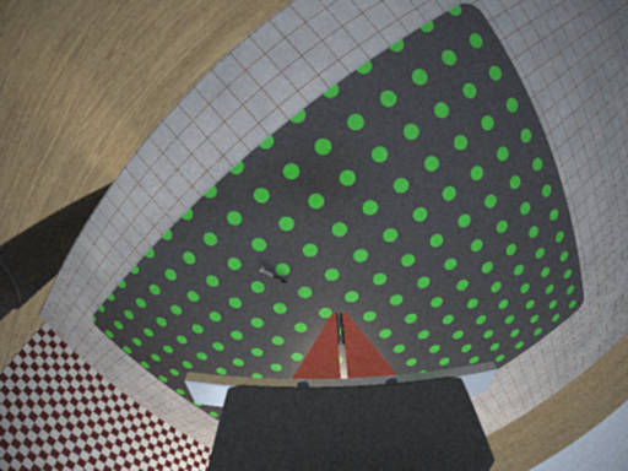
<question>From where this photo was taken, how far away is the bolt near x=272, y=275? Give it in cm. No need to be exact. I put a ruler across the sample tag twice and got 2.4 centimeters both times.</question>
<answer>25 centimeters</answer>
